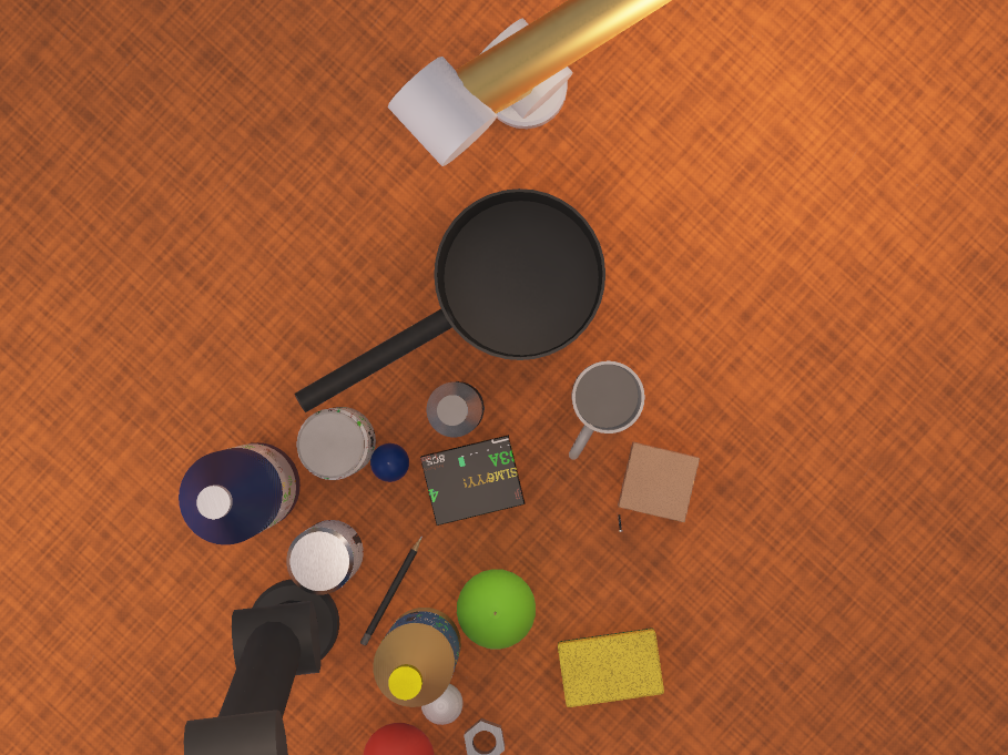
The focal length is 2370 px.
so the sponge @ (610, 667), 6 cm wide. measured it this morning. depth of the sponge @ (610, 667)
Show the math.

True size = 6.0 cm, as given
Edge pixels: (605, 634), (615, 700)
Size in pixels = √((615 − 605)² + (700 − 634)²) = 67 px
Distance = focal length × true size ÷ size in pixels = 2370 × 6.0 ÷ 67 = 212.2 cm
